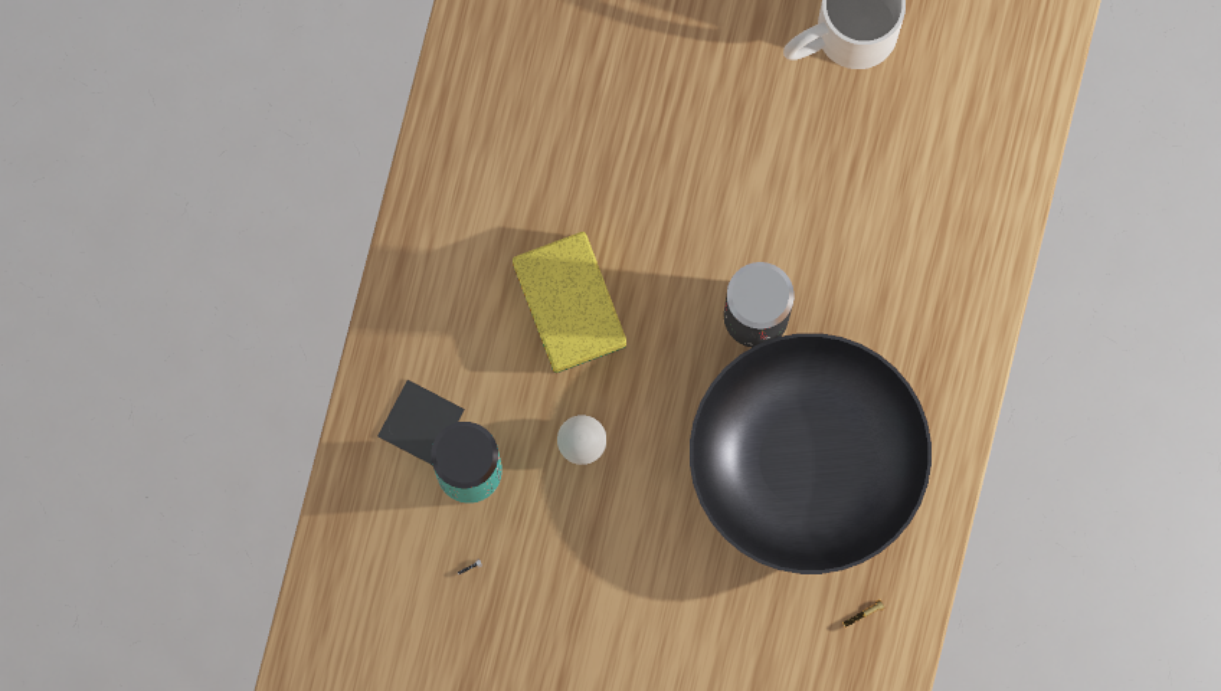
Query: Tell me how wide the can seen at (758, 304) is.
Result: 0.05 meters
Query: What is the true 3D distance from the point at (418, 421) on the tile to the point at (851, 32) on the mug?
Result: 0.48 meters
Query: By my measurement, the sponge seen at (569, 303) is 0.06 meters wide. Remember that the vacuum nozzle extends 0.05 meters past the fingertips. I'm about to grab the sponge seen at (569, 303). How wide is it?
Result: 0.06 meters
